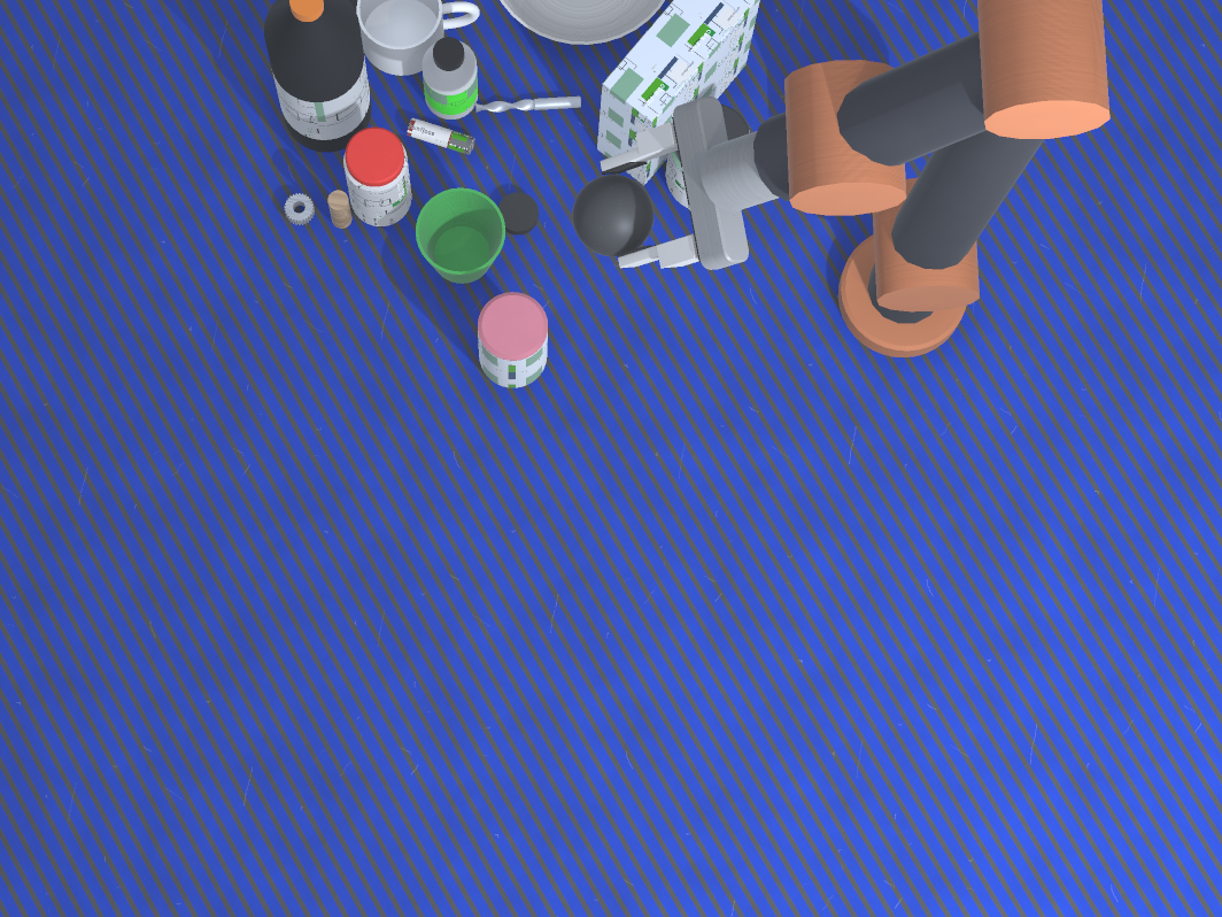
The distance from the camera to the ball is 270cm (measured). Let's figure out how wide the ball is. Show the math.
Depth = 270.0 cm (as stated)
Endpoints: (584, 187), (641, 244)
Span in pixels = sqrt((641 - 584)^2 + (244 - 187)^2) = 81 px
Focal length ≈ 3060 px
True span = depth * span in pixels / focal length = 270.0 * 81 / 3060 = 7.1 cm
